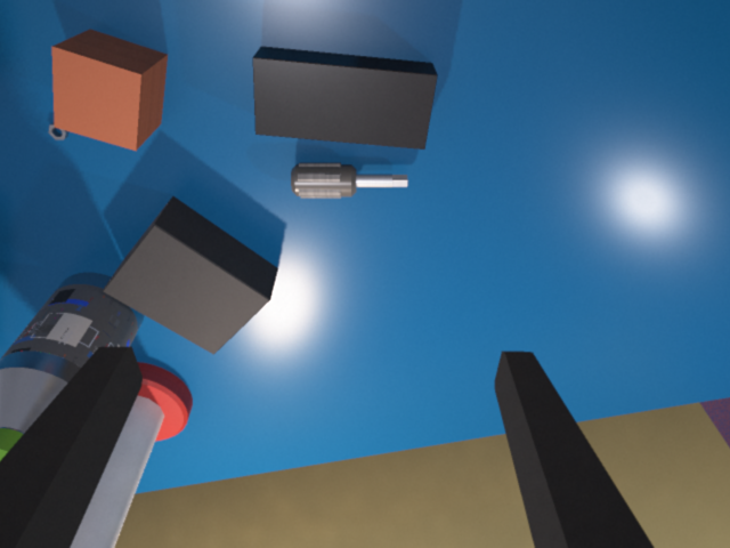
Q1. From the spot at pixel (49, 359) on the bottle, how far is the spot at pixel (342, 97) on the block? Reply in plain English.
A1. approx 0.243 m

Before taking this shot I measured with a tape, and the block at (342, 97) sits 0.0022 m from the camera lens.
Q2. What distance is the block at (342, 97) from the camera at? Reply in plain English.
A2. Roughly 0.282 m. The 0.0022 m figure must have the wrong number or unit.

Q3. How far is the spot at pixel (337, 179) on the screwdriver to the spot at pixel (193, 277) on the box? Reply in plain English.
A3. That's roughly 0.118 m.

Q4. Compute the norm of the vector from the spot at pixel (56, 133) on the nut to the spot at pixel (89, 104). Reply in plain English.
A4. 0.072 m

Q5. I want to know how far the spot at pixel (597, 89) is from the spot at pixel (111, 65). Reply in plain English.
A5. Approximately 0.273 m.

